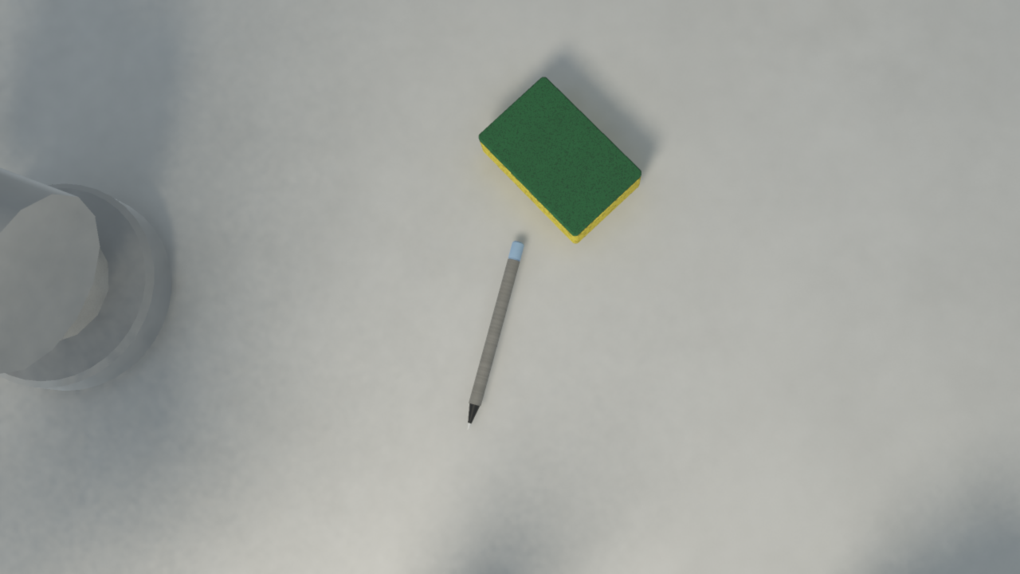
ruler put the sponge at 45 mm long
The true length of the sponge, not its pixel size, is 45 mm.
